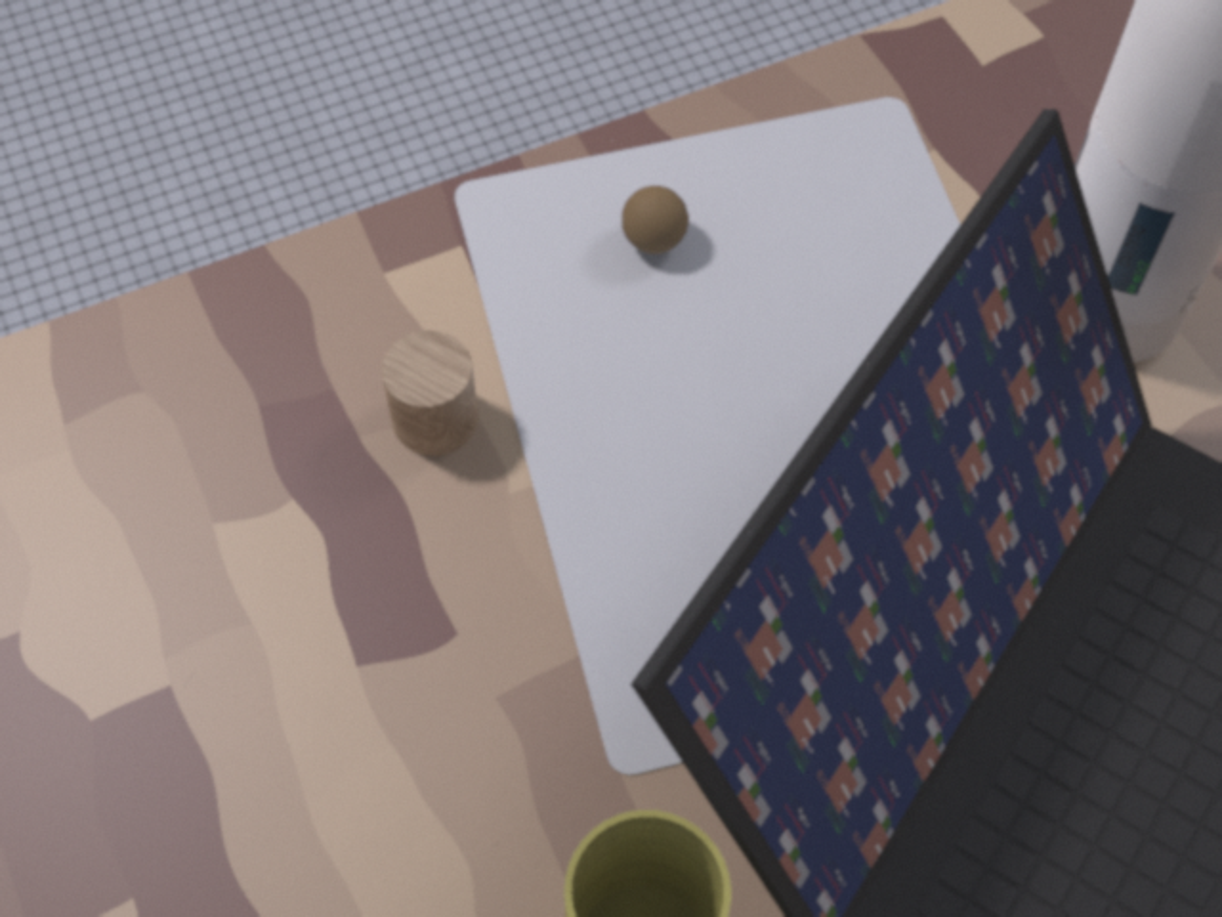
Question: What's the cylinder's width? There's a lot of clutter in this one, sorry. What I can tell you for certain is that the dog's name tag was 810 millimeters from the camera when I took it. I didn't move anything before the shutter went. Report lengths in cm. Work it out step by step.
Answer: Distance ≈ 92.3 cm
Edges: (389, 401), (475, 384)
Size in the image = √((475 - 389)² + (401 - 384)²) = 88 px
Focal length ≈ 1740 px
Actual size = distance · size in the image / focal length = 92.3 · 88 / 1740 = 4.7 cm
